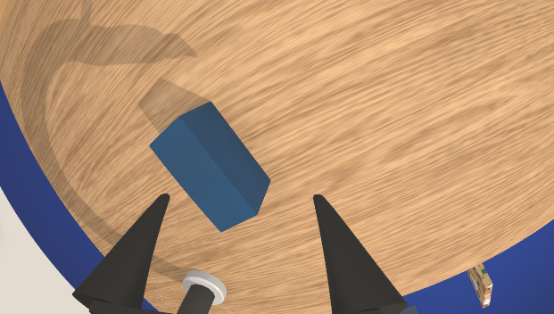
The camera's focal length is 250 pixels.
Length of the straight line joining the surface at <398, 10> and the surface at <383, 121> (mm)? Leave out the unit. 130
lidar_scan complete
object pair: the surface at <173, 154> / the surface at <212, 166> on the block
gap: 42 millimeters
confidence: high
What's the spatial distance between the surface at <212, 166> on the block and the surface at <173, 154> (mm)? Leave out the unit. 42
